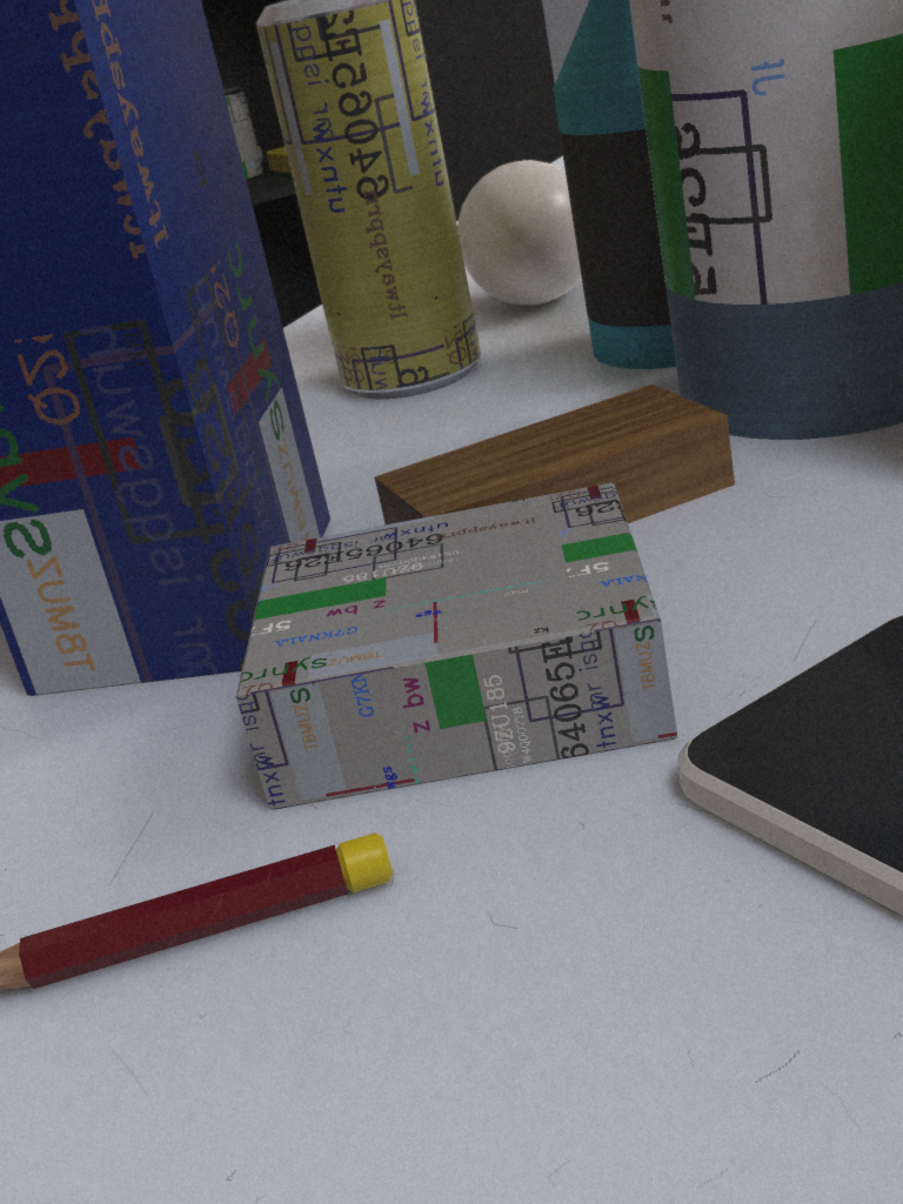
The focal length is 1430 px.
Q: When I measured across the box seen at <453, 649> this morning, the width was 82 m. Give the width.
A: I think there's been a mix-up: it looks like 82 mm, not 82 m.
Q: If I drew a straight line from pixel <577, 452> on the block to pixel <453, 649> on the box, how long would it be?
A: 118 mm
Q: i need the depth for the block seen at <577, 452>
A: 376 mm
